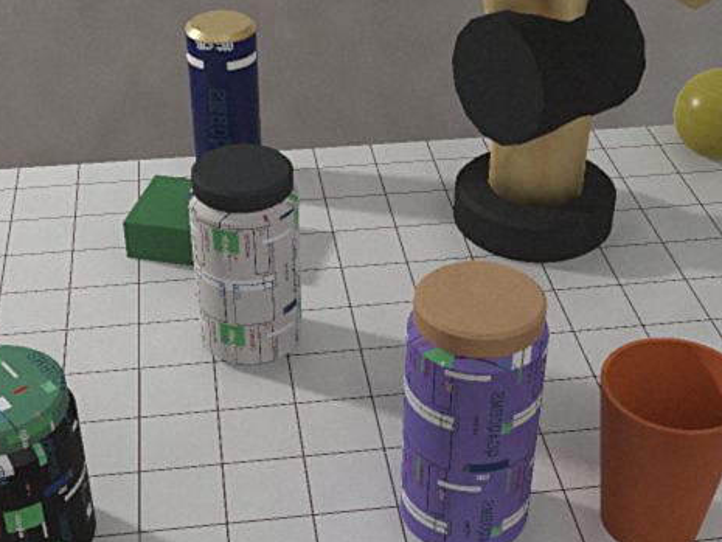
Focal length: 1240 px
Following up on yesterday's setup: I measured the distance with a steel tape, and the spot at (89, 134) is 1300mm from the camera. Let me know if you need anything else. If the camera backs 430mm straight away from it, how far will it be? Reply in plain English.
Going by the figure you gave, it's 1730mm.
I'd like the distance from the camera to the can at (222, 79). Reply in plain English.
That's 881mm.
